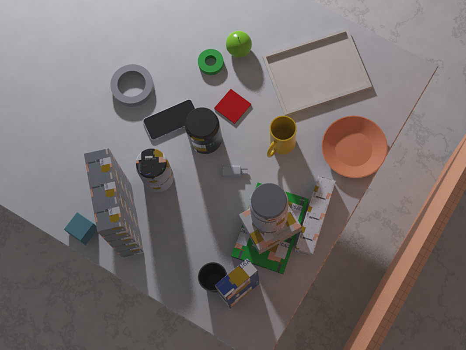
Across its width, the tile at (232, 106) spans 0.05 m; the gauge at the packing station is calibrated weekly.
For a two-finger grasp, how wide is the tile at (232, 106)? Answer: 0.05 m, as you mentioned.
